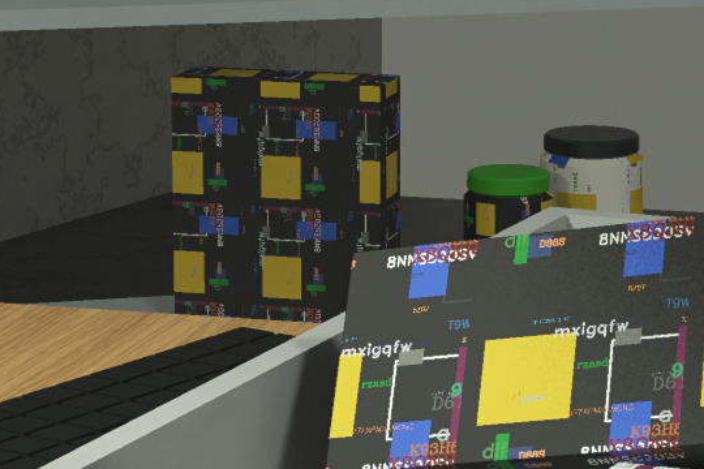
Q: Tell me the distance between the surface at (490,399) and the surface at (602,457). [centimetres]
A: approx 4.1 centimeters
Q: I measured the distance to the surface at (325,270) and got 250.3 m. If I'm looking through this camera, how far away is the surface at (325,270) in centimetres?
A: It looks closer to 250.3 centimeters, so I'd double-check that 250.3 m.
